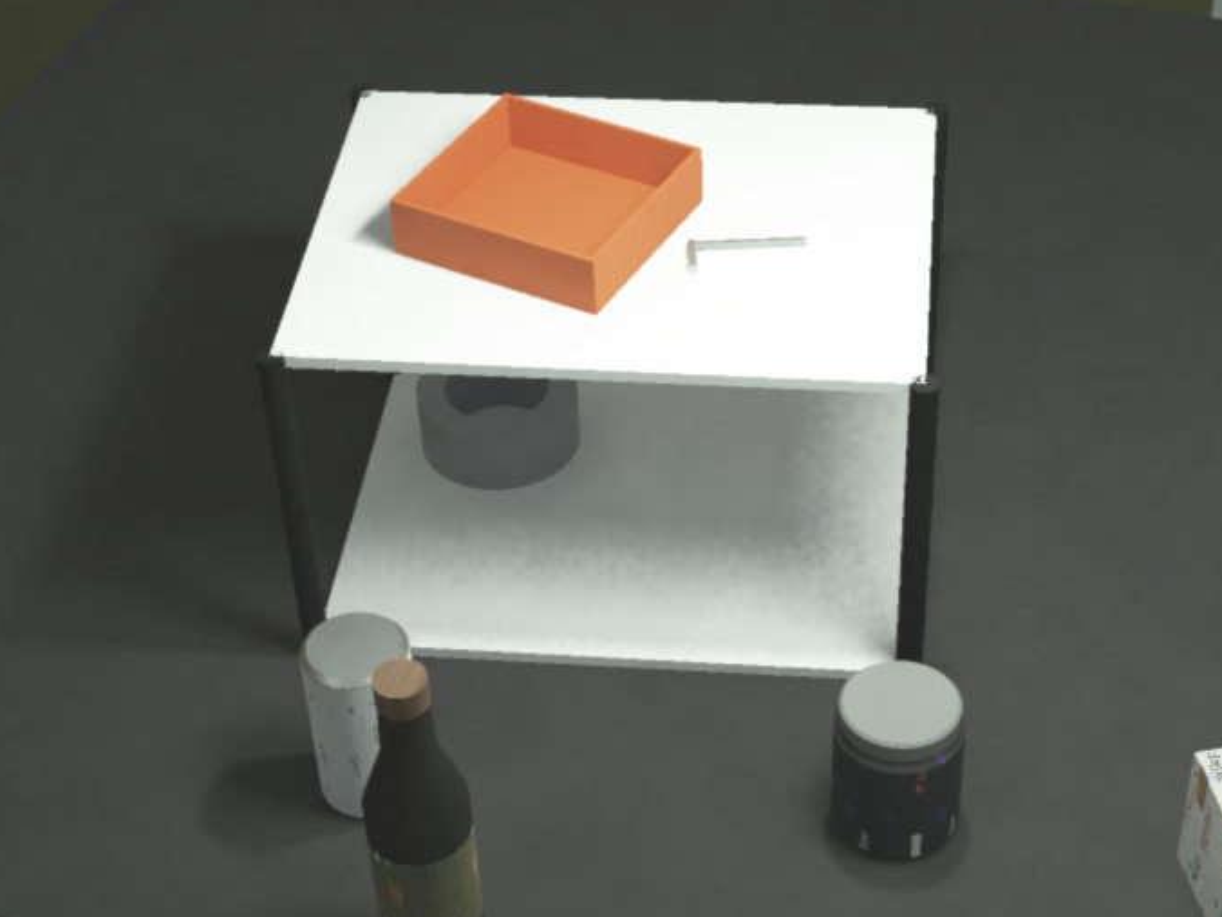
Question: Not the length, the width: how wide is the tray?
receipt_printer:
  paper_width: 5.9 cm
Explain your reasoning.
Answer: Depth: about 158.3 cm
Opposite edges: (425, 167), (668, 237)
Span in pixels = sqrt((668 - 425)^2 + (237 - 167)^2) = 253 px
Focal length: about 2510 px
Real span = depth * span in pixels / focal length = 158.3 * 253 / 2510 = 16.0 cm
